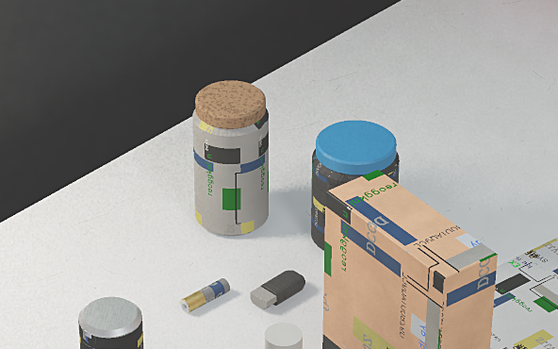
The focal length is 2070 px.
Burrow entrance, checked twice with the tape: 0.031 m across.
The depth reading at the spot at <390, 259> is 1.7 m.
